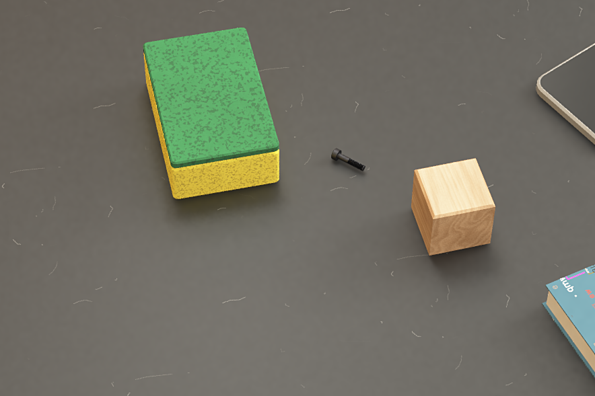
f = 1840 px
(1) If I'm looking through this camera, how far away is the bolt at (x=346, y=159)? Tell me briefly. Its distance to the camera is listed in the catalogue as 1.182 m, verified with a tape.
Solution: 1.182 m, going by the figure you gave.
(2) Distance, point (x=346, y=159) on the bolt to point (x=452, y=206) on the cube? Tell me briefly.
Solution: Straight line: 0.097 m.
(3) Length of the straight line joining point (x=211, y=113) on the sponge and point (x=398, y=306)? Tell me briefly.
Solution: I get 0.173 m.
